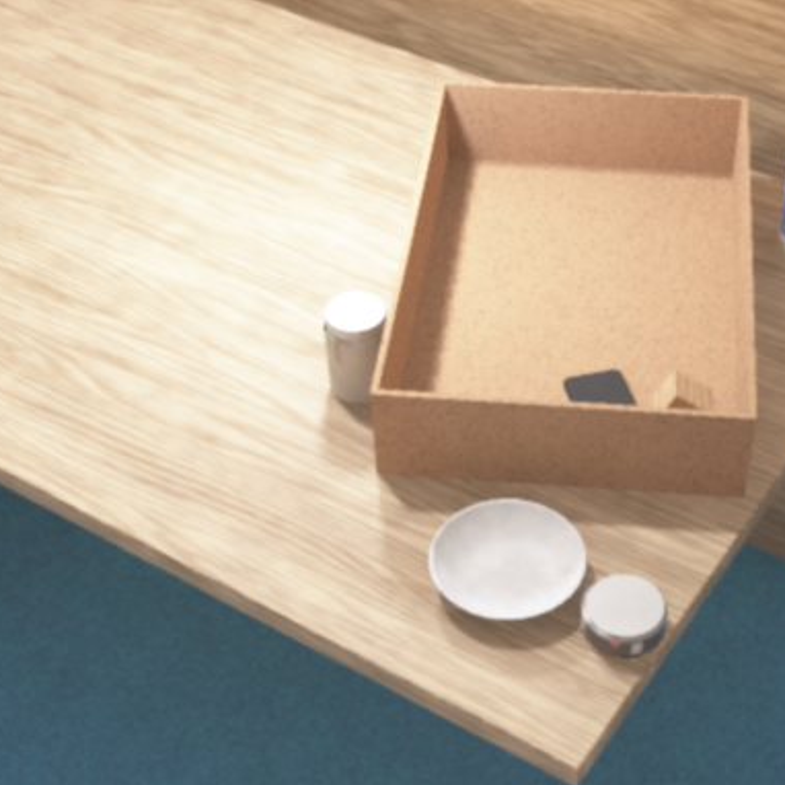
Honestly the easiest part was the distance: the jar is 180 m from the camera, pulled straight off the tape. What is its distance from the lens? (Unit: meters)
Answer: Roughly 1.74 m. The 180 m figure must have the wrong number or unit.
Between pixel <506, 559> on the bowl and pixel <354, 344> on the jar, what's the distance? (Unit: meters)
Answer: 0.3 m
